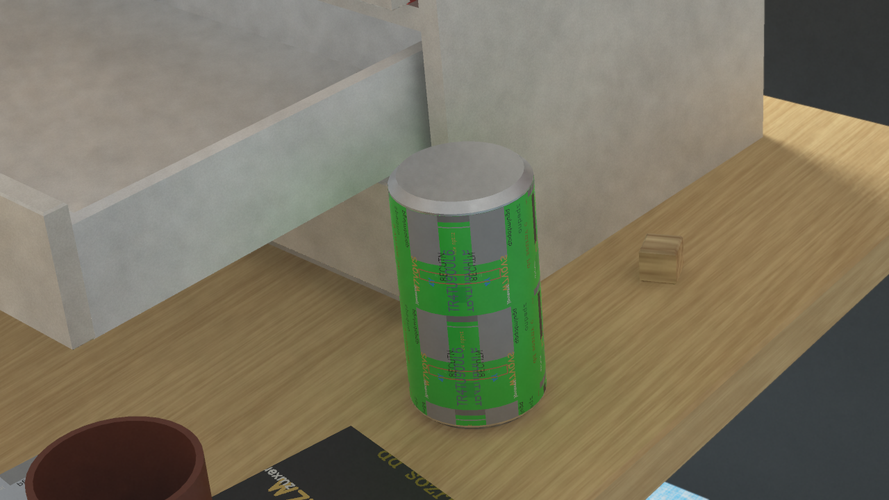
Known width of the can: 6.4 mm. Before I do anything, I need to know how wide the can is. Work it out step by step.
6.4 mm can't be right, so I'll go by the picture.
Depth: about 82.3 cm
Edge pixels: (399, 291), (539, 279)
Apparent span = sqrt((539 - 399)^2 + (291 - 279)^2) = 141 px
Focal length: about 1800 px
True span = depth * apparent span / focal length = 82.3 * 141 / 1800 = 6.4 cm
